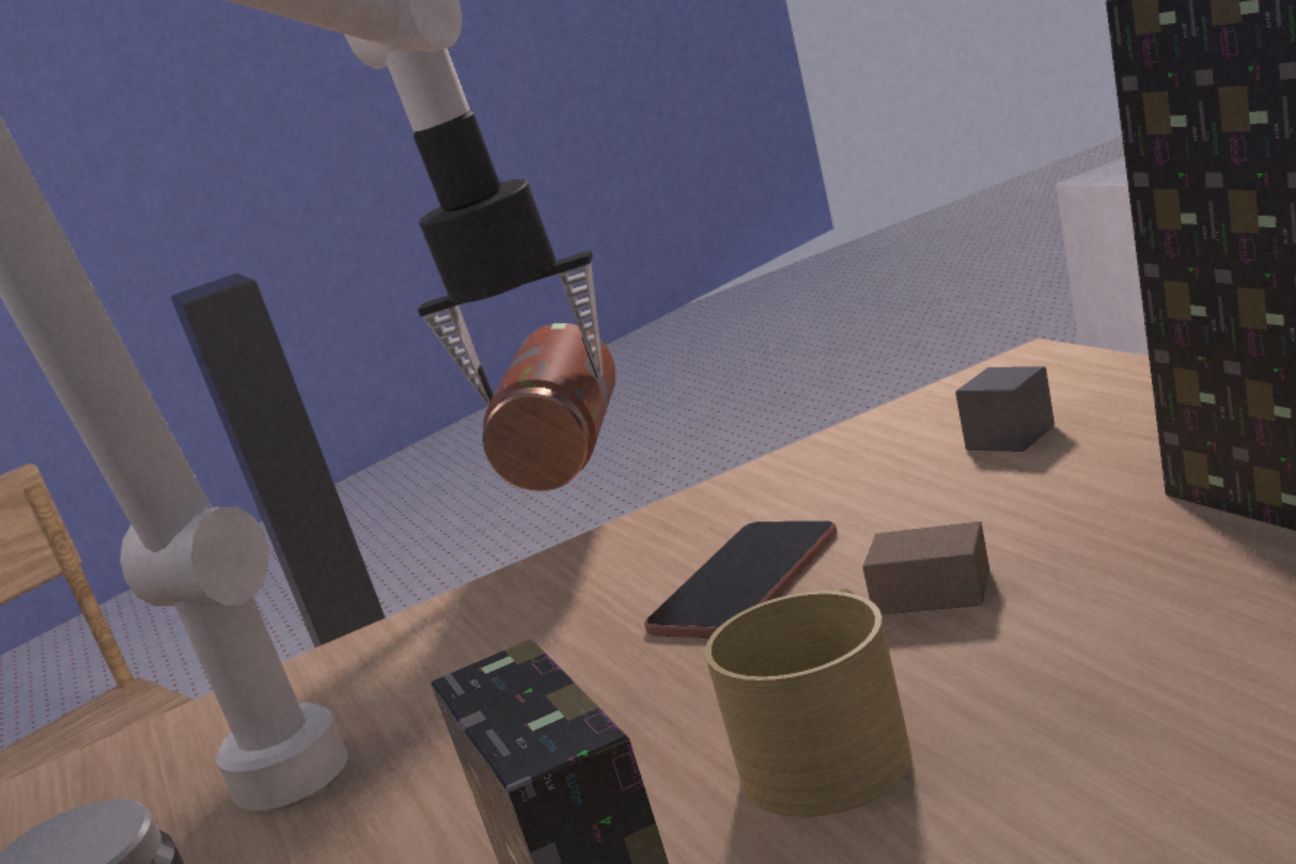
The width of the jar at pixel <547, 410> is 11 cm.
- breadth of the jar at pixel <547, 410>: 11 cm
